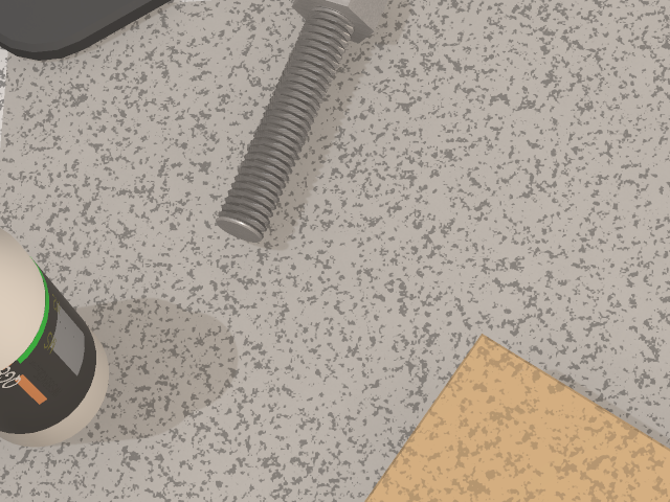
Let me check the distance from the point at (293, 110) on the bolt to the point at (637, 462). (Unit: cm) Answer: approx. 15.8 centimetres
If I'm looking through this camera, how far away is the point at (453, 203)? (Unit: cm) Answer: approx. 60.4 centimetres
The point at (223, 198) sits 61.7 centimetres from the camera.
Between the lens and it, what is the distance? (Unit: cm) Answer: 61.7 centimetres
